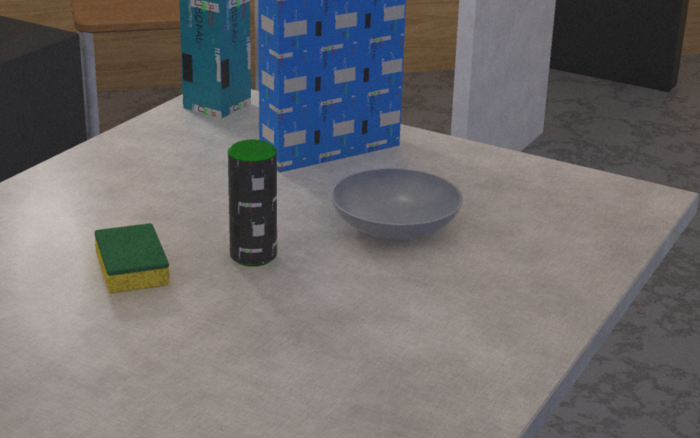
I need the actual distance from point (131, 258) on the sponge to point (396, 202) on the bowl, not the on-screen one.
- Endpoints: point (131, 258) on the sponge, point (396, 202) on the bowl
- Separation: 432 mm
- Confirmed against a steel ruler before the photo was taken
432 mm

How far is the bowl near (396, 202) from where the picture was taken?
1836 mm

